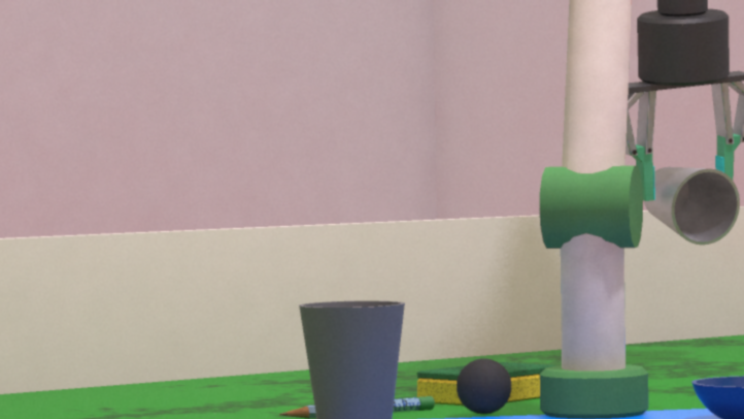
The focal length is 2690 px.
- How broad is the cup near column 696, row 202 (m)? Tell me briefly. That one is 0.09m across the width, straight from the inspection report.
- You said it's 0.09m.
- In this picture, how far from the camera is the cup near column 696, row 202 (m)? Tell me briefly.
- Depth: 2.8m.
